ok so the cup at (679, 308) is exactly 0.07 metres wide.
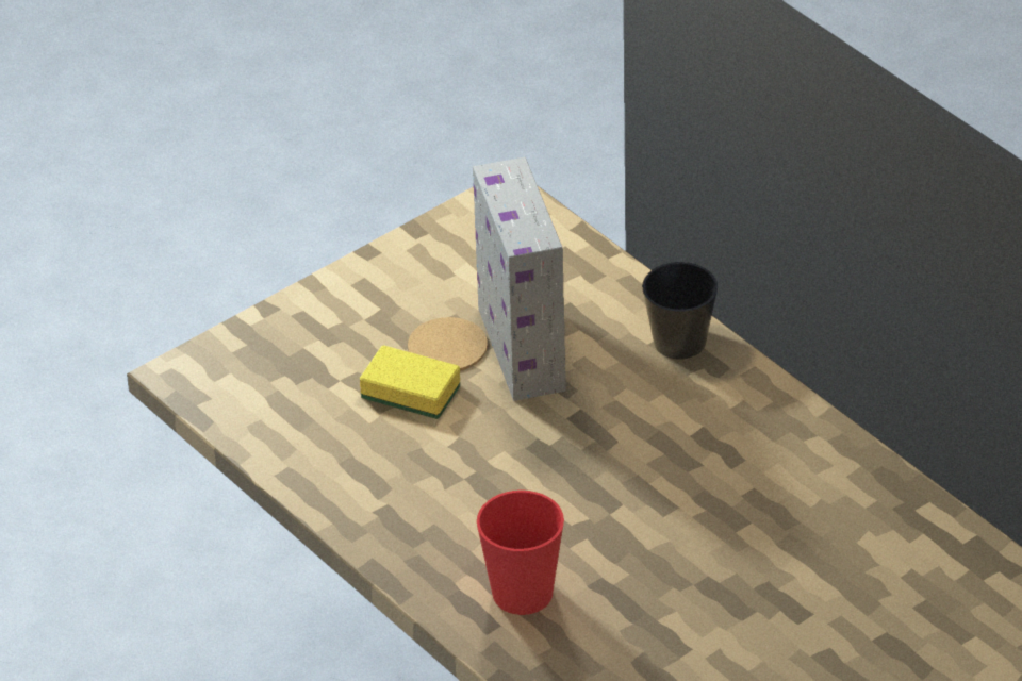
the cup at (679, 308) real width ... 0.07 metres
